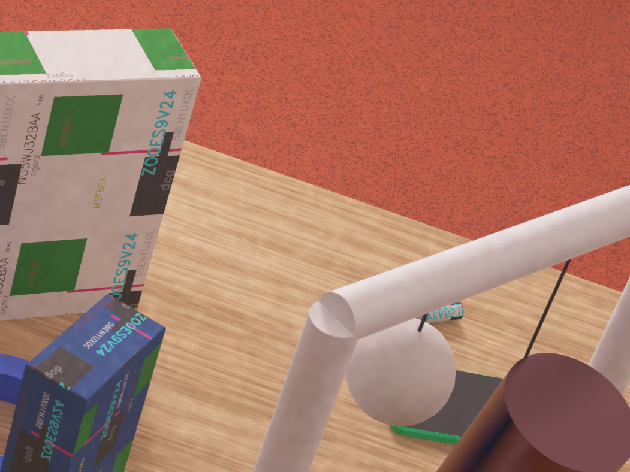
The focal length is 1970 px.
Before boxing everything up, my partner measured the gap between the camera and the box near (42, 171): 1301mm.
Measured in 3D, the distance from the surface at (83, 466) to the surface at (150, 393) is 228mm.
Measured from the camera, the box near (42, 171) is 1301mm away.
